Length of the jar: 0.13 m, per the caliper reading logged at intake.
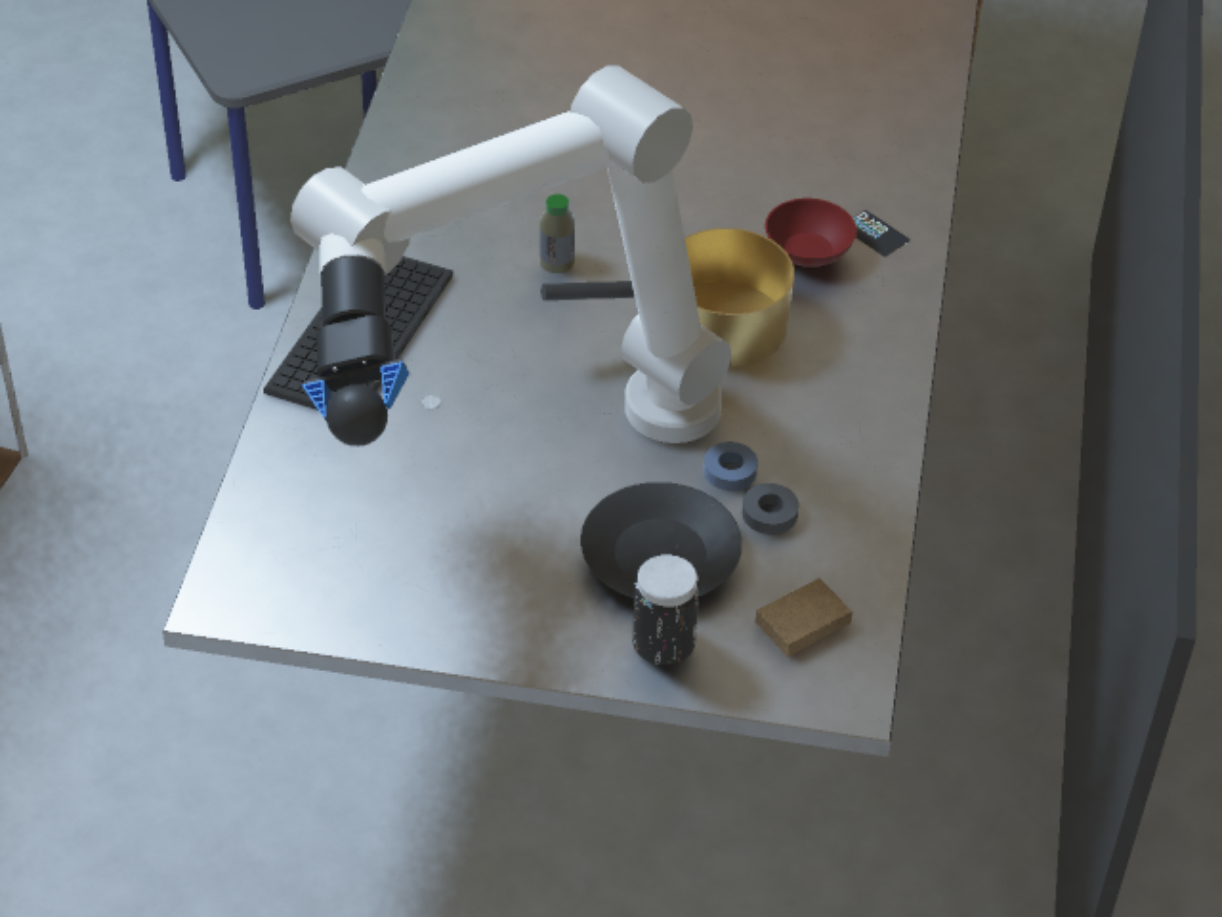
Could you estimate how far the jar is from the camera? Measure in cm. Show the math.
Actual size = 13.0 cm, as given
Edge pixels: (663, 664), (668, 557)
Apparent size = sqrt((668 - 663)^2 + (664 - 557)^2) = 107 px
Focal length ≈ 2450 px
Depth = focal length * actual size / apparent size = 2450 * 13.0 / 107 = 297.7 cm
